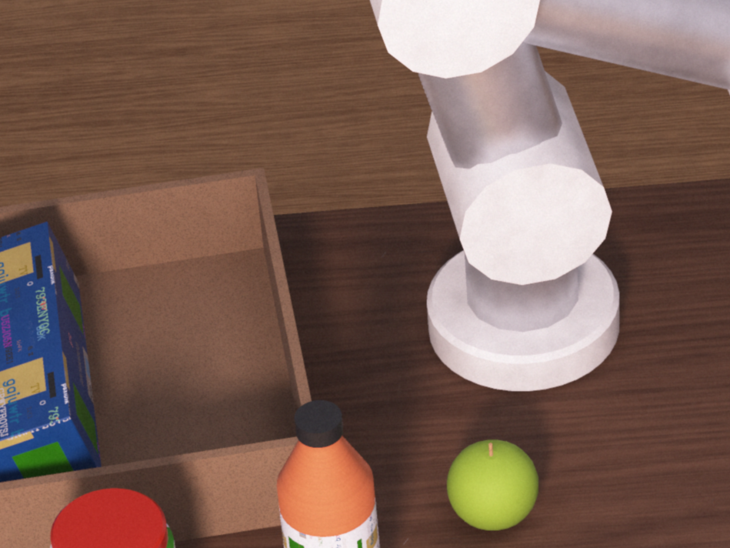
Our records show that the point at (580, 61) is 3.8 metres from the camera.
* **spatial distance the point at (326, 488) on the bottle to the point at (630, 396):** 0.34 metres.
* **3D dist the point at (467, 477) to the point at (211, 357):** 0.27 metres.
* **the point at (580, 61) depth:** 3.8 metres.
